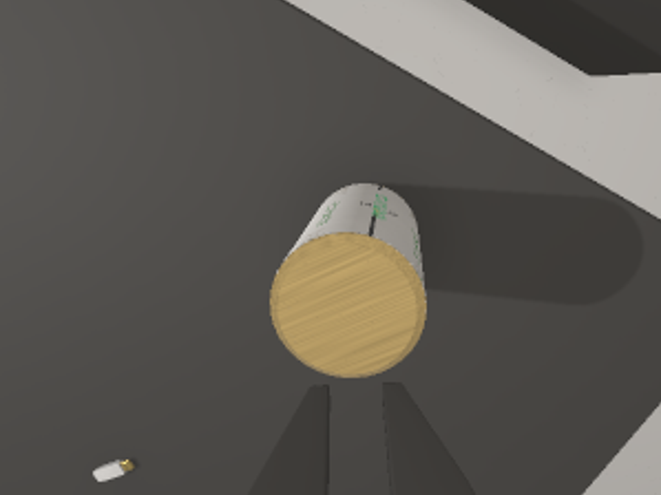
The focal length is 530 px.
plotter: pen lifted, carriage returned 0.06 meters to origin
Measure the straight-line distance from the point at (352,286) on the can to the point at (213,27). approximately 0.188 meters
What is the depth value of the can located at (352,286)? approximately 0.214 meters
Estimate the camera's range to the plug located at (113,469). approximately 0.406 meters
